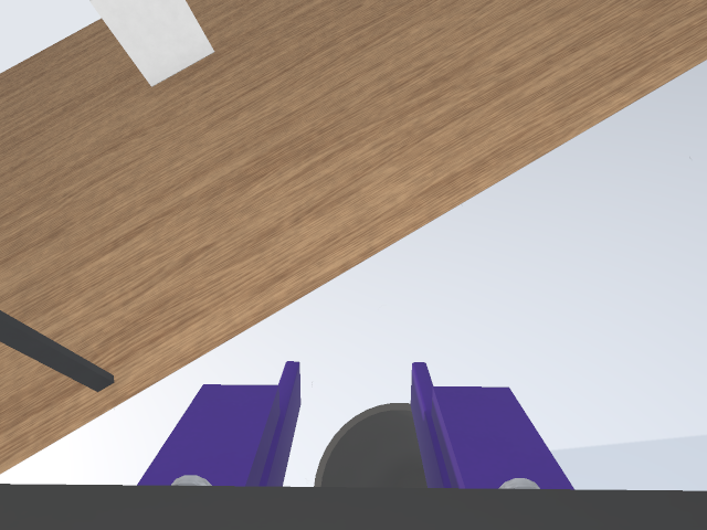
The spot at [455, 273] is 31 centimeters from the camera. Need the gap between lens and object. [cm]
31 centimeters.

